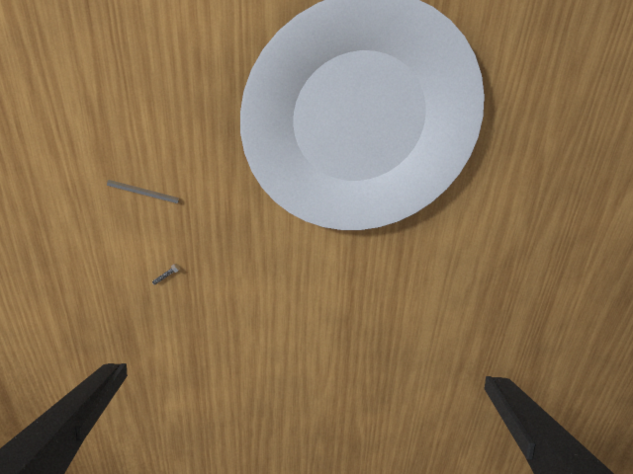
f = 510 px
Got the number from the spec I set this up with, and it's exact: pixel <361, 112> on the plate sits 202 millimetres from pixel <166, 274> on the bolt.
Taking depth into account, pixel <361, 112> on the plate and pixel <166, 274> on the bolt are 202 millimetres apart.
